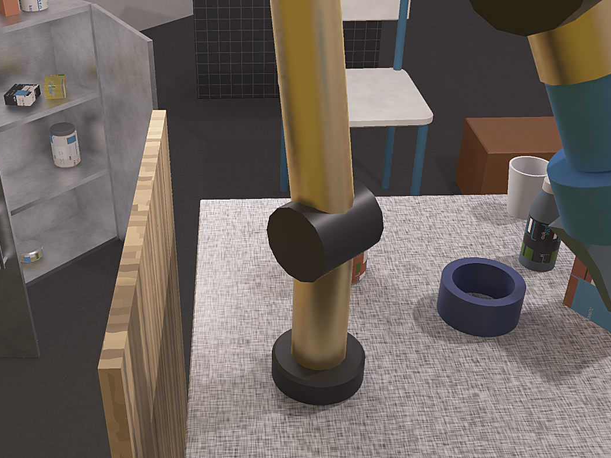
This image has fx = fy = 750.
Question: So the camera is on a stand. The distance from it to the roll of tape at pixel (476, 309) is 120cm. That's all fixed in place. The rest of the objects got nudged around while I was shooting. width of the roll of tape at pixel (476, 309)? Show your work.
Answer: Depth = 120.0 cm, as given
Edge pixels: (439, 288), (521, 306)
Apparent size = sqrt((521 - 439)^2 + (306 - 288)^2) = 84 px
True size = depth * apparent size / focal length = 120.0 * 84 / 750 = 13.4 cm
